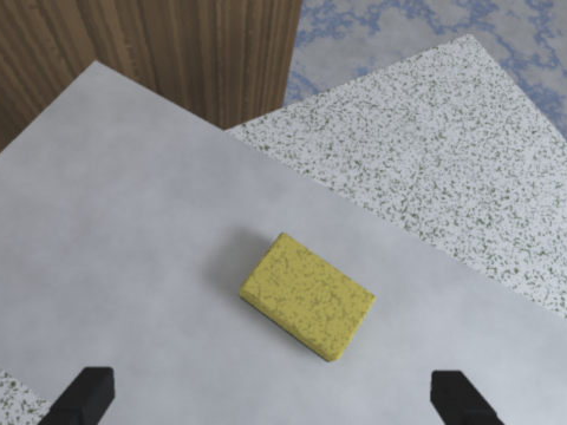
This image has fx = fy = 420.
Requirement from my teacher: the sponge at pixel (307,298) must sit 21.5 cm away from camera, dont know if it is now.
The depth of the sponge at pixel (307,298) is 32.2 cm.
